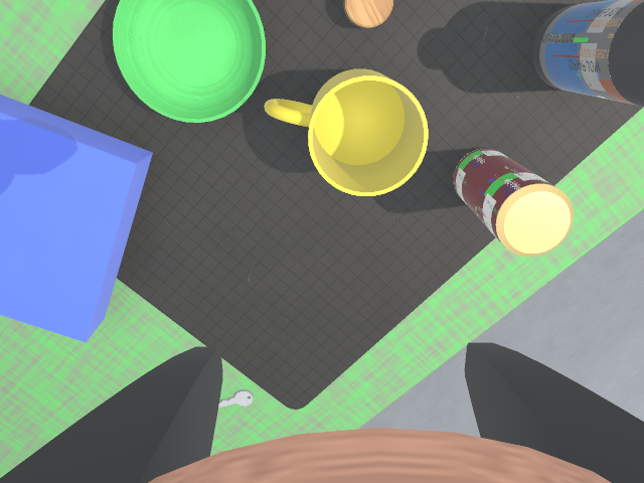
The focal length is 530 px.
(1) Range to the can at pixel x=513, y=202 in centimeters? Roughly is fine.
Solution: 36 cm.
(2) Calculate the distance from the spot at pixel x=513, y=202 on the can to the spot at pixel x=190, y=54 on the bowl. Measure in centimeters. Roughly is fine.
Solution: 29 cm
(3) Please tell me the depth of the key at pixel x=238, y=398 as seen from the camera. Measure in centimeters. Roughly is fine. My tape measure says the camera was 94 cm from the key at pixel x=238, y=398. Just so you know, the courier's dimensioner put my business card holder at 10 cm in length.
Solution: I'll go with the given 94 cm.
